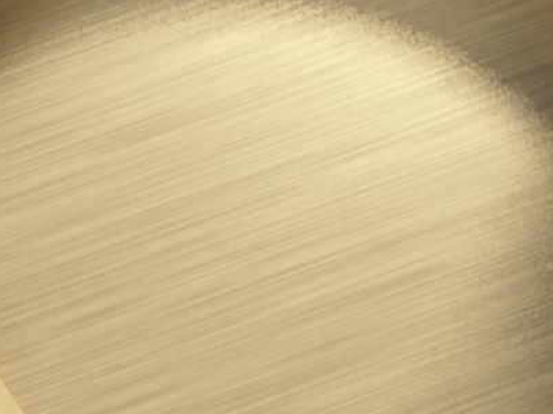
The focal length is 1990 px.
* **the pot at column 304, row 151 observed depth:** 0.4 metres
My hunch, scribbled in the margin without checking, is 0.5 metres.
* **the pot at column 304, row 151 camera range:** 0.4 metres
